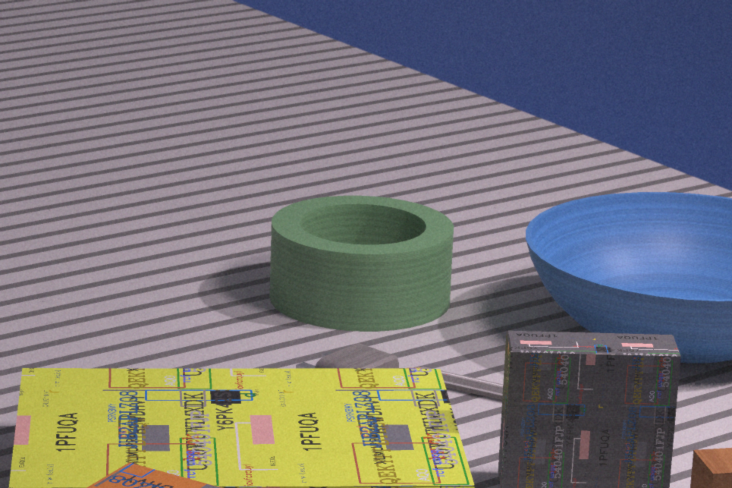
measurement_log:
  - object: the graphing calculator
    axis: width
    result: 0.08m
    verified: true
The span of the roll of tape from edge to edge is 0.11m.
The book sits 1.24m from the camera.
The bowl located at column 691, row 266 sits 1.56m from the camera.
